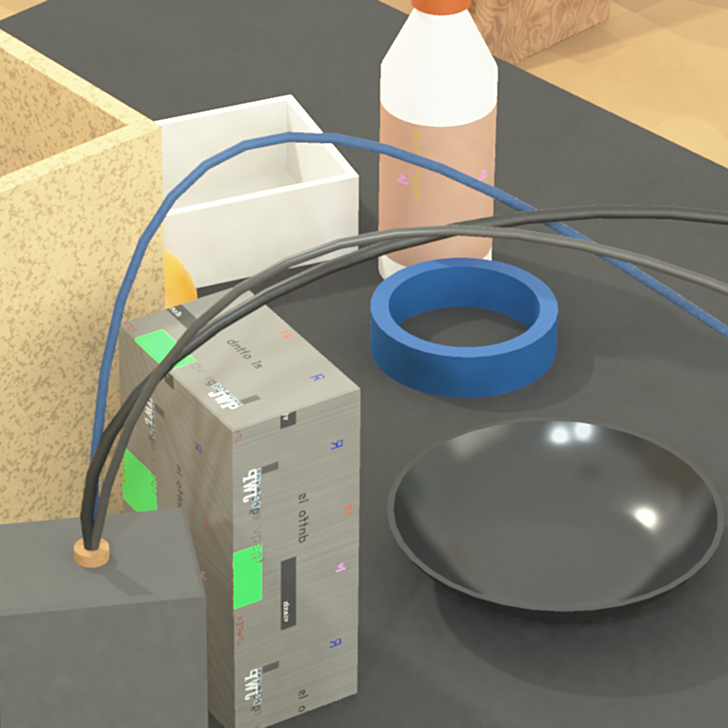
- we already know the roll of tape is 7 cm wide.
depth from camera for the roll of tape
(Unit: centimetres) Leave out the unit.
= 147
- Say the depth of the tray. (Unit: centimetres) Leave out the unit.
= 160
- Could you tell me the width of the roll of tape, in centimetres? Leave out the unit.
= 7
